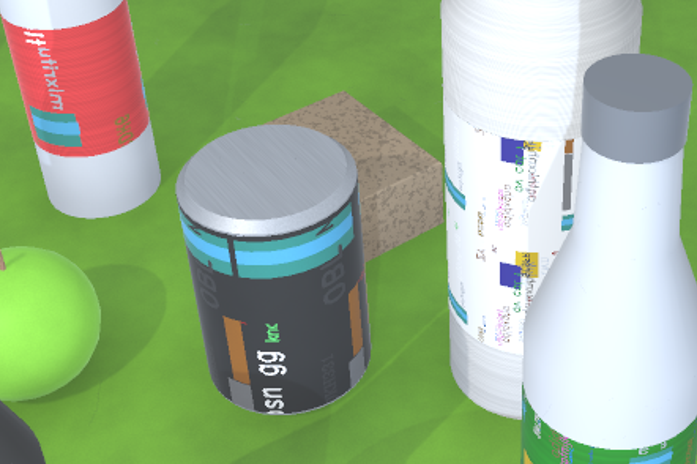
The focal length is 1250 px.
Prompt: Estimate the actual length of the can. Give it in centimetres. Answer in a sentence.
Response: The longest visible dimension of the can is 12.6 centimeters.

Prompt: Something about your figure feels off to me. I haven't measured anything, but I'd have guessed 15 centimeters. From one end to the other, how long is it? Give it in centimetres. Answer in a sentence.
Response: Along its longest axis, the can measures 12.6 centimeters.

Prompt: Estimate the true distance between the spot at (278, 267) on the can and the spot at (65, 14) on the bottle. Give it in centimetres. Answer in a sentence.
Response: A string stretched from the spot at (278, 267) on the can to the spot at (65, 14) on the bottle would measure 18.8 centimeters.

